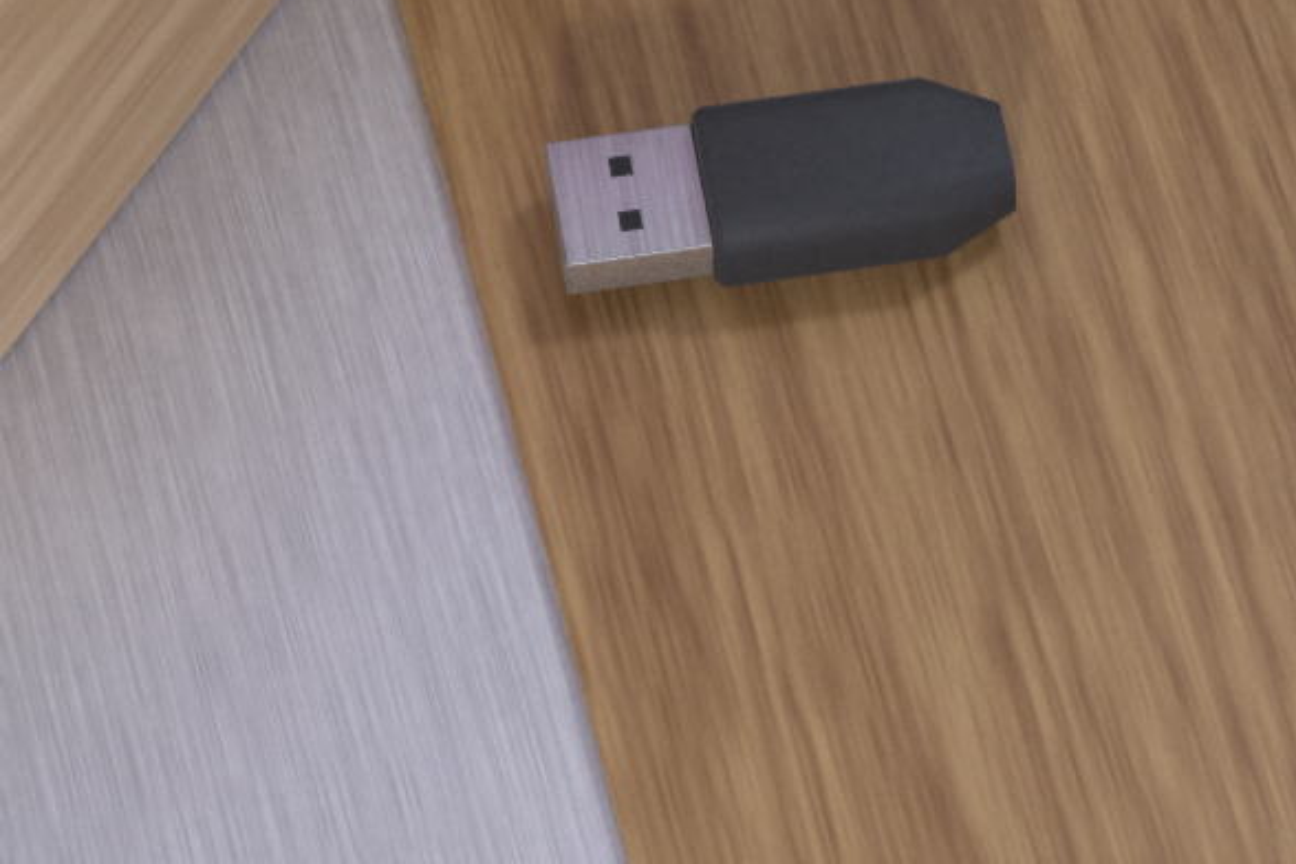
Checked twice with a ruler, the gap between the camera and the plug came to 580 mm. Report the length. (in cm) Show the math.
Distance from the camera ≈ 58.0 cm (as stated)
Edges: (554, 219), (1011, 155)
Apparent size = √((1011 − 554)² + (219 − 155)²) = 461 px
Focal length ≈ 7280 px
Physical size = distance from the camera × apparent size / focal length = 58.0 × 461 / 7280 = 3.7 cm
